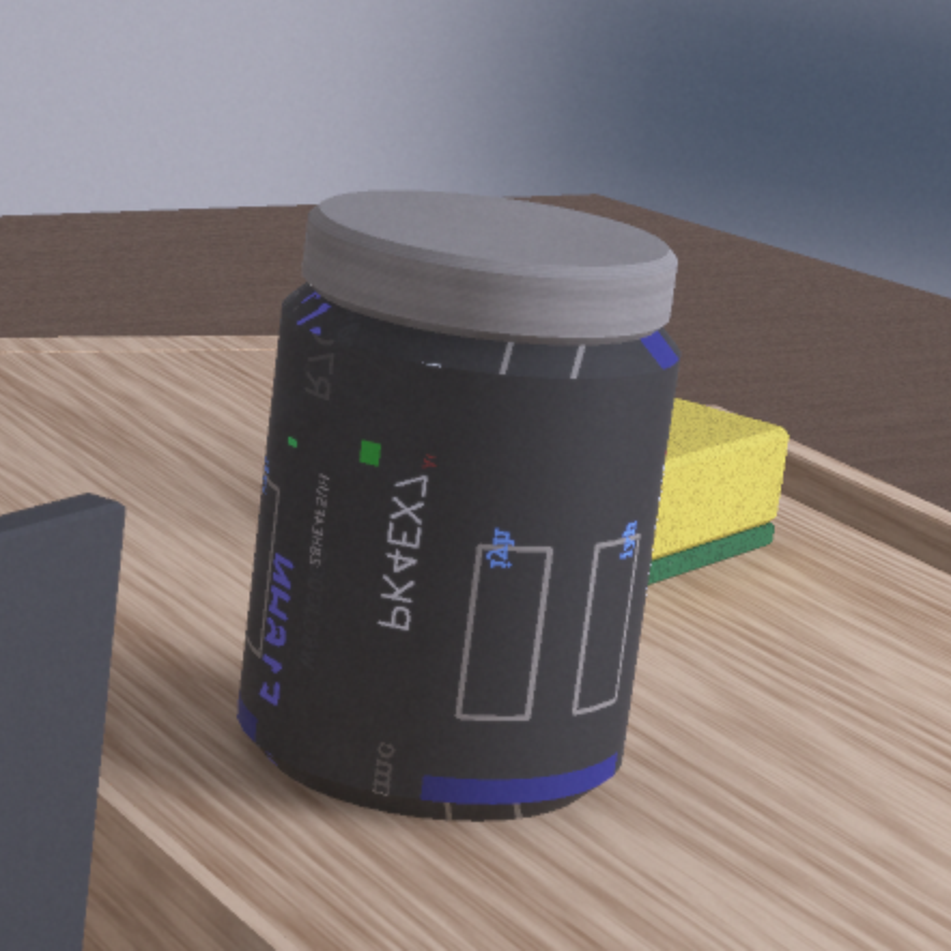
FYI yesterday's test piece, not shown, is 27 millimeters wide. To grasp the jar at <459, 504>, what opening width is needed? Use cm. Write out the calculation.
Distance ≈ 59.2 cm
Edges: (263, 479), (653, 535)
Span in the image = sqrt((653 - 263)^2 + (535 - 479)^2) = 394 px
Focal length ≈ 3080 px
Real span = distance * span in the image / focal length = 59.2 * 394 / 3080 = 7.6 cm
